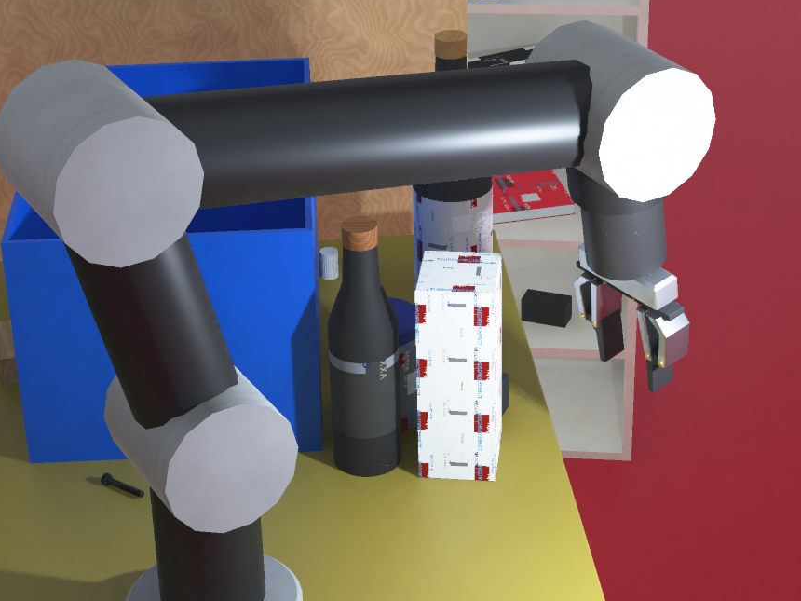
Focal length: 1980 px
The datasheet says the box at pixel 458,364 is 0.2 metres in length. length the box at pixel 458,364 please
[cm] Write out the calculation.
Physical span ~ 20.0 cm (given)
There's nothing to calculate: the length is 20.0 cm.
